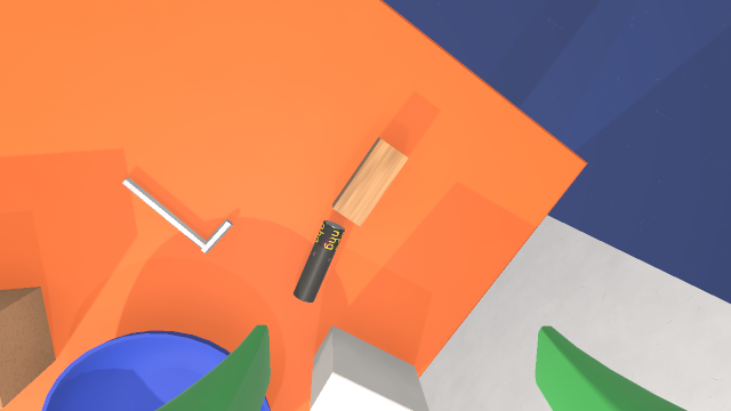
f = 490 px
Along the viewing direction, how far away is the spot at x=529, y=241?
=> Along the camera's viewing axis, the spot at x=529, y=241 is 113 cm out.
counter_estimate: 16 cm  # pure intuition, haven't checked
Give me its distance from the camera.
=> The range from the camera to the spot at x=529, y=241 is 113 cm.
